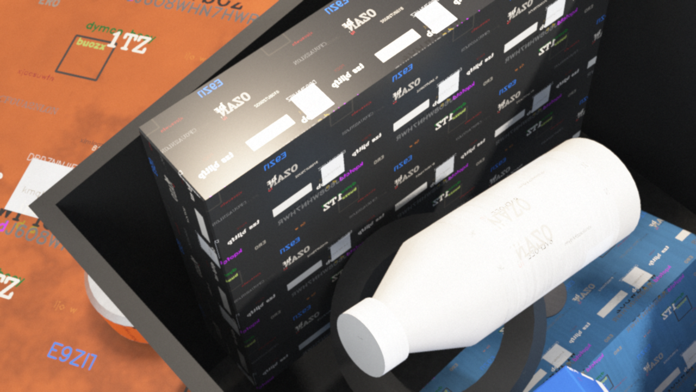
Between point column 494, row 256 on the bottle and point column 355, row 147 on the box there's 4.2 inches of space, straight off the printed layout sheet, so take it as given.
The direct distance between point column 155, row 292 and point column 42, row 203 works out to 5.7 inches.
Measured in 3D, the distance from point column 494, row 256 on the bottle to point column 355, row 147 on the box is 4.2 inches.
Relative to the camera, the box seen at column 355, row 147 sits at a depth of 26 inches.
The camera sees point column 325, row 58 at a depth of 25.1 inches.
